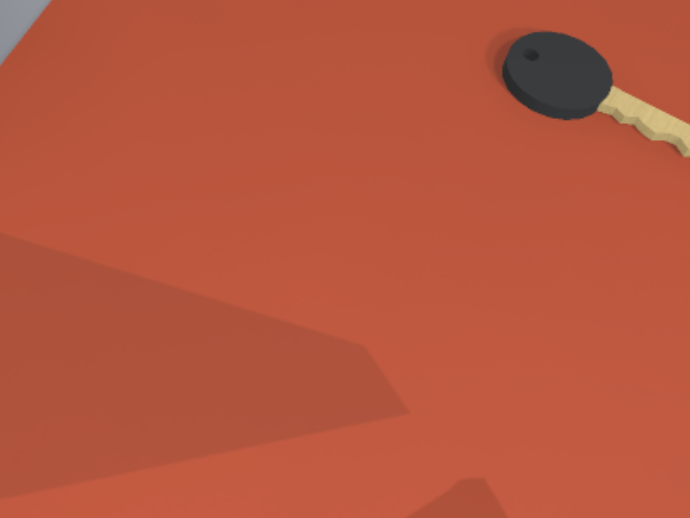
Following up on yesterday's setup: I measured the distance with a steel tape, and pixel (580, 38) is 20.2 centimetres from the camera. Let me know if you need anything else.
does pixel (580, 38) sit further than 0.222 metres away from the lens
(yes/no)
No.
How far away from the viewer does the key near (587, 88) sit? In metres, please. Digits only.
0.19
